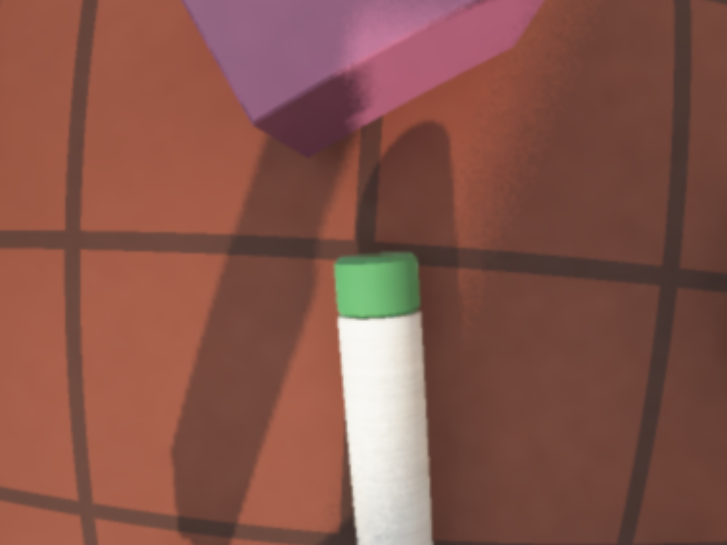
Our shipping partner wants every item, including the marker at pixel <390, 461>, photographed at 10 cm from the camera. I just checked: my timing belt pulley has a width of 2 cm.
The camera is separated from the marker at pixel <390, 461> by 11 cm.
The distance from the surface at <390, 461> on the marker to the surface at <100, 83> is 9 cm.
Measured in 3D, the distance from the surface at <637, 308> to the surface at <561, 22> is 6 cm.
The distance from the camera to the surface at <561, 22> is 11 cm.
